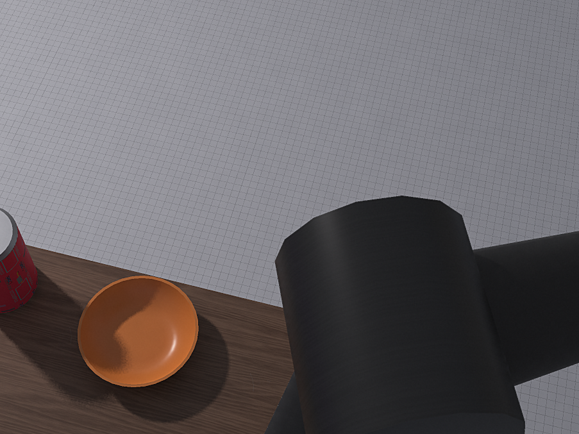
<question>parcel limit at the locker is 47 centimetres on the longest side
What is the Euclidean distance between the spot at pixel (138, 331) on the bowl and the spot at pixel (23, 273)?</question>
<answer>Roughly 13.4 centimetres</answer>
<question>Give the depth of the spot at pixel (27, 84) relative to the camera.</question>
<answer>Roughly 220 centimetres</answer>
